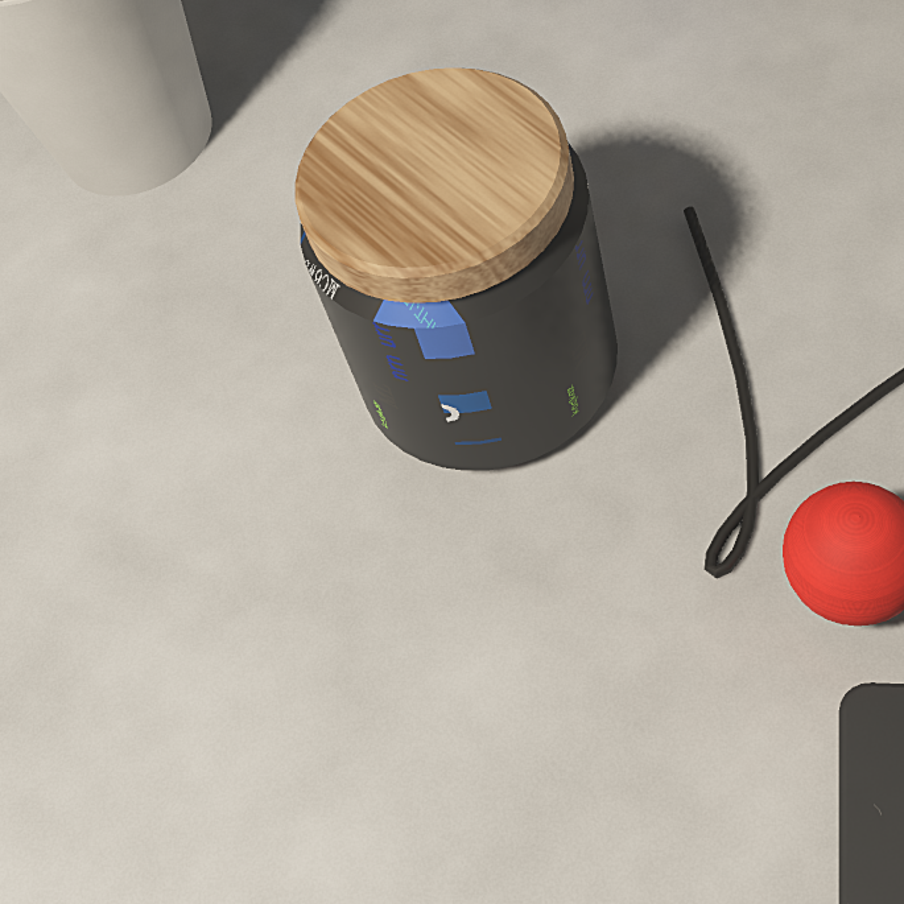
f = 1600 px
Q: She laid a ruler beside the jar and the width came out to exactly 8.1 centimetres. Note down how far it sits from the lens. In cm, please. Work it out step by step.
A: Real size ≈ 8.1 cm (from the question)
Edges: (319, 296), (598, 243)
Apparent size = √((598 − 319)² + (296 − 243)²) = 284 px
Distance from the camera = focal length × real size / apparent size = 1600 × 8.1 / 284 = 45.6 cm
